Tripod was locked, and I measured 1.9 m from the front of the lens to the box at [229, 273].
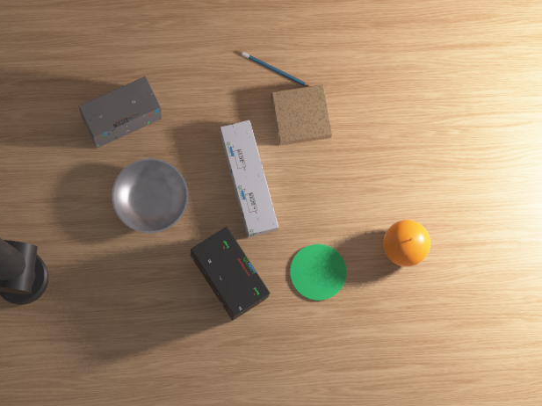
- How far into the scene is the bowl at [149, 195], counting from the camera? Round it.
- 2 m from the camera.
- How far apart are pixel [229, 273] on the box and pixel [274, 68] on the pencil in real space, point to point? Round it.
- Straight line: 0.3 m.
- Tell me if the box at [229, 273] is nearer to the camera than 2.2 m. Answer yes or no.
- Yes.
